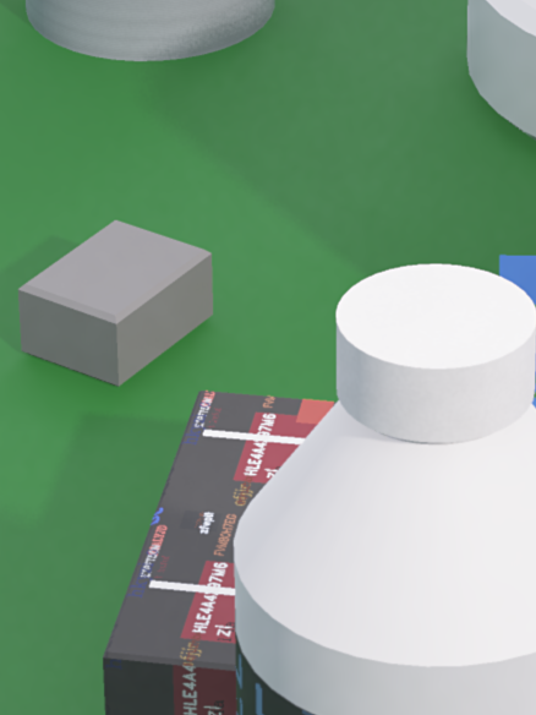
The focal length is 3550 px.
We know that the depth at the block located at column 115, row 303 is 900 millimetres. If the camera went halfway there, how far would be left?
450 millimetres.

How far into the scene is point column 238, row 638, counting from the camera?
650 millimetres.

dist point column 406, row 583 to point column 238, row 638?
46 millimetres.

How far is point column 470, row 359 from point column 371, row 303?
25 millimetres.

